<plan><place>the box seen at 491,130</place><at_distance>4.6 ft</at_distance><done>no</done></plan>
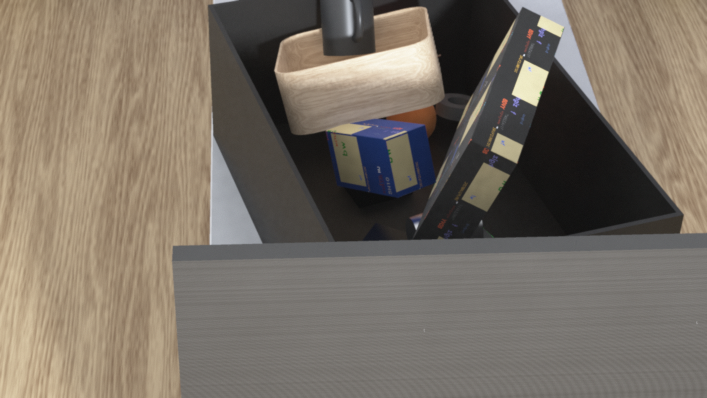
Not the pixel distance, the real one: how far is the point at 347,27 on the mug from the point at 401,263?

2.6 ft.

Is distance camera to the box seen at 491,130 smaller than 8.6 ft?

Yes.

